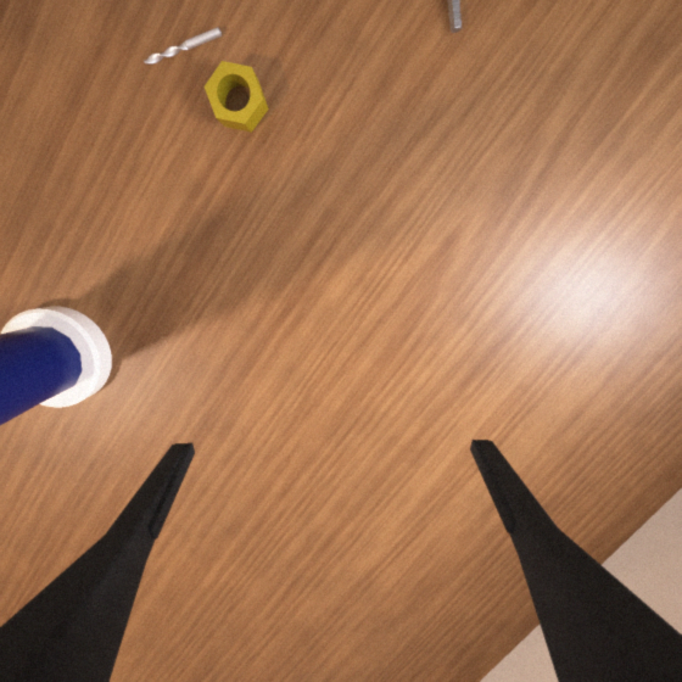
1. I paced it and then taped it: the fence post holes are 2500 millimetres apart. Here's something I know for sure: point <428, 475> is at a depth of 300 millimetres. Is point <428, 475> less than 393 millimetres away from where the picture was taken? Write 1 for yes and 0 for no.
1
